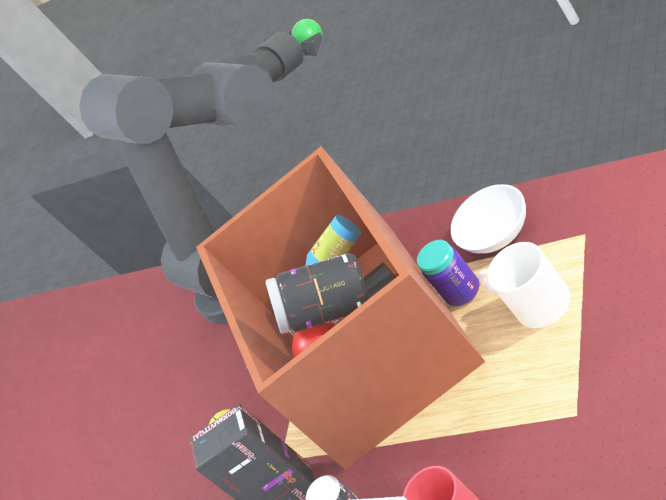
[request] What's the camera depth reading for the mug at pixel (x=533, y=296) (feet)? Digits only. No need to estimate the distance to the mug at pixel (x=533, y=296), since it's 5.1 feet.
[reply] 5.1
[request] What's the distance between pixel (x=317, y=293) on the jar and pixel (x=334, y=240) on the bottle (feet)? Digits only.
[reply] 0.6
